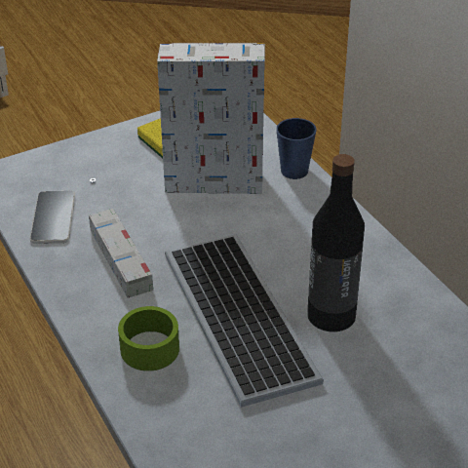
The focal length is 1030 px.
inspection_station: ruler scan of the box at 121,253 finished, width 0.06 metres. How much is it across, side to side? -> 0.06 metres
